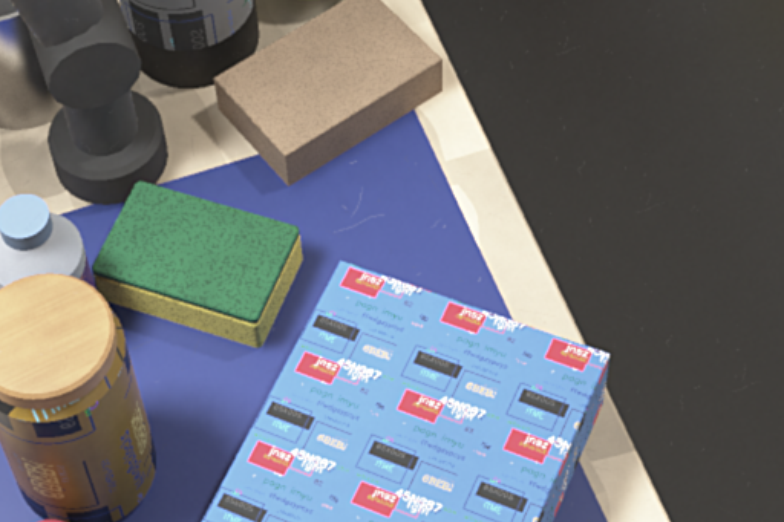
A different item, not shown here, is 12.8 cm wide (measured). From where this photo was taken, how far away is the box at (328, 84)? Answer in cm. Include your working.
True size ~ 8.6 cm
Edges: (296, 29), (364, 138)
Size in pixels = sqrt((364 - 296)**2 + (138 - 29)**2) = 128 px
Focal length ~ 1870 px
Depth = focal length * true size / size in pixels = 1870 * 8.6 / 128 = 125.6 cm
